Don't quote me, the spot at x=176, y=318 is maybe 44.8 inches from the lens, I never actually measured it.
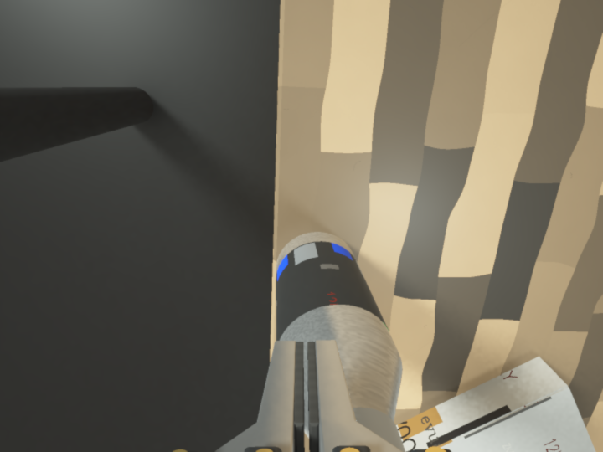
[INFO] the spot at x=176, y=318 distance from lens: 46.8 inches
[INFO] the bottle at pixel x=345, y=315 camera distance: 5.7 inches
